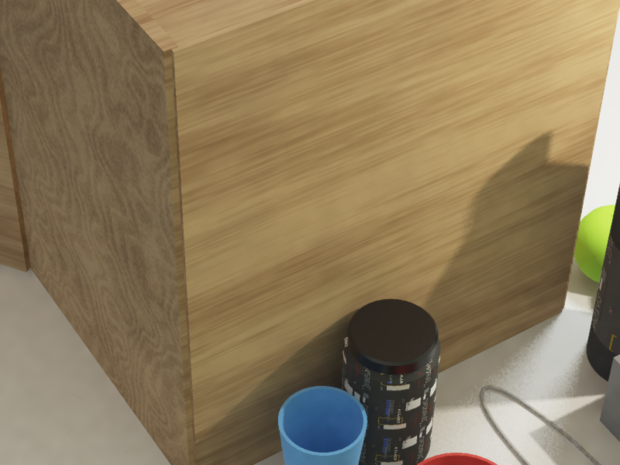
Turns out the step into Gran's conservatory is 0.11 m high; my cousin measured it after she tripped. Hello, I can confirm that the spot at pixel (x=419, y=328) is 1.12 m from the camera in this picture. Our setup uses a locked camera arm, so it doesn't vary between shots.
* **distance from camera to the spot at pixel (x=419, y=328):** 1.12 m
